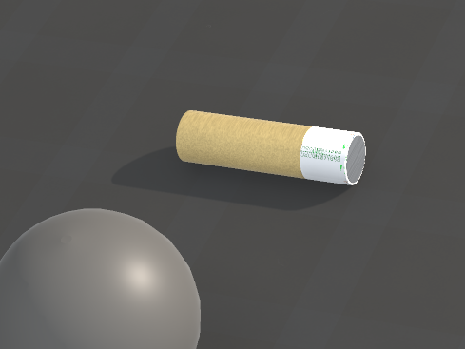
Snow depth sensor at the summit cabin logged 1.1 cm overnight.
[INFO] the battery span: 6.7 cm
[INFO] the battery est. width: 1.7 cm
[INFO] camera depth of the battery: 72.1 cm
